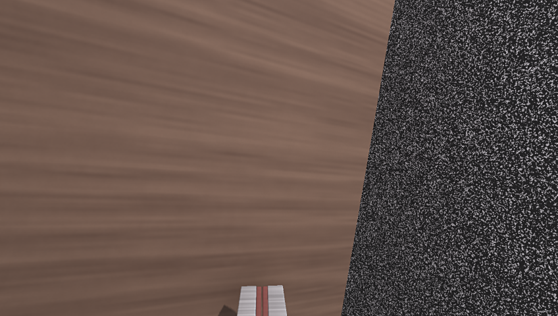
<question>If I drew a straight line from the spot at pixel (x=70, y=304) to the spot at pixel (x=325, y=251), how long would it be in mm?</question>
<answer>As the crow flies, the spot at pixel (x=70, y=304) to the spot at pixel (x=325, y=251) is 124 millimeters.</answer>
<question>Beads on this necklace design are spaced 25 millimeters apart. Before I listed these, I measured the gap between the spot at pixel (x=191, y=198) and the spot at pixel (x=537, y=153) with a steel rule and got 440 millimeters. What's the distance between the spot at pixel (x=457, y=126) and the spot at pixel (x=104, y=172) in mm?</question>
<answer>A string stretched from the spot at pixel (x=457, y=126) to the spot at pixel (x=104, y=172) would measure 501 millimeters.</answer>
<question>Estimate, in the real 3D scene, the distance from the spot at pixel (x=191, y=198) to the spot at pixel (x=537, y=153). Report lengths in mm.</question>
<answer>Between the spot at pixel (x=191, y=198) and the spot at pixel (x=537, y=153), the distance is 440 millimeters.</answer>
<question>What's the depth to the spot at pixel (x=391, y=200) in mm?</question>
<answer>Seen from the camera, the spot at pixel (x=391, y=200) lies at a depth of 572 millimeters.</answer>
